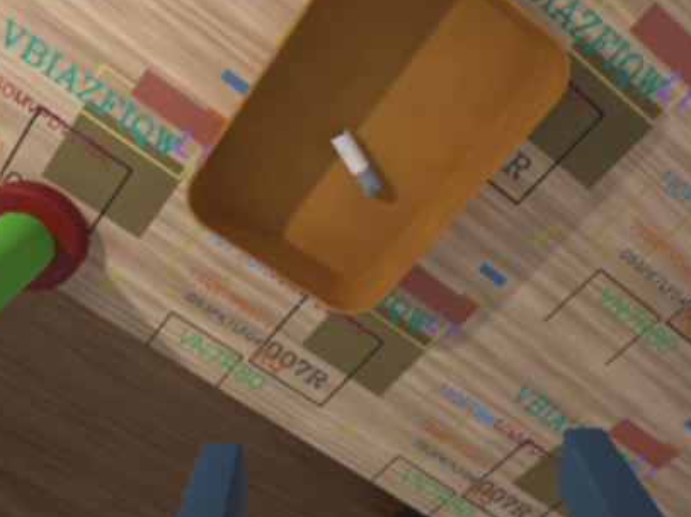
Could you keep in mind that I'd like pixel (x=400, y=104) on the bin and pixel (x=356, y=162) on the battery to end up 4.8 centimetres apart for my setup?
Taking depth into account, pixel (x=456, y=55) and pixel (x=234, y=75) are 16 centimetres apart.
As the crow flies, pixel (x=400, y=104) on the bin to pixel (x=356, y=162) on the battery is 5.3 centimetres.
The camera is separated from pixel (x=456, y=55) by 37.9 centimetres.
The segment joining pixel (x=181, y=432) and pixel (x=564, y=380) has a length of 140.9 centimetres.
